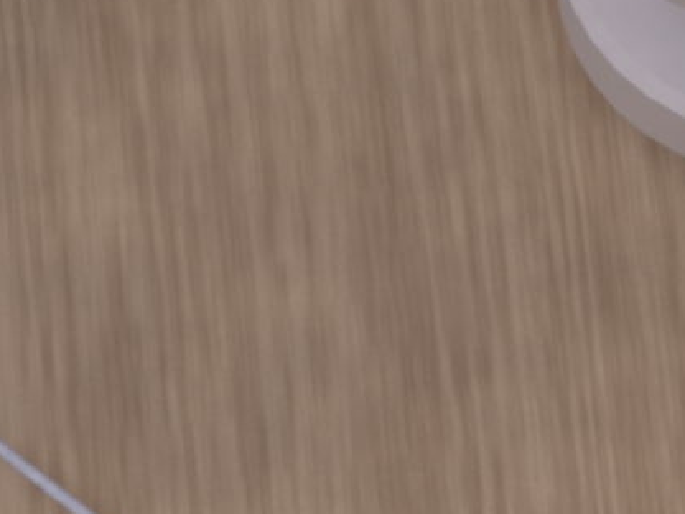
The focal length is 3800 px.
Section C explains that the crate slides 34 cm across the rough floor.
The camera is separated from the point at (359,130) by 102.9 cm.
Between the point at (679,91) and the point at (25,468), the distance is 19.7 cm.
